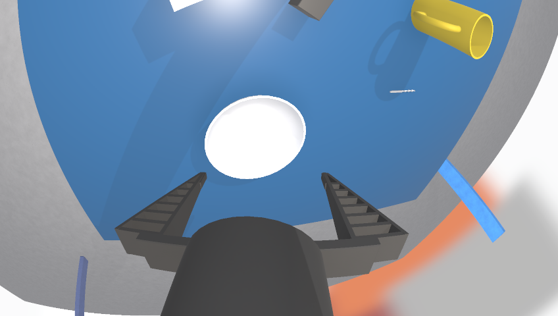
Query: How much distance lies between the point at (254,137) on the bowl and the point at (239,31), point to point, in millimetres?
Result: I get 157 millimetres.
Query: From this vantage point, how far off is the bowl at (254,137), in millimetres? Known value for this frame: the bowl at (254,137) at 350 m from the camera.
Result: About 346 millimetres, going by the photo. Is 350 m a typo?
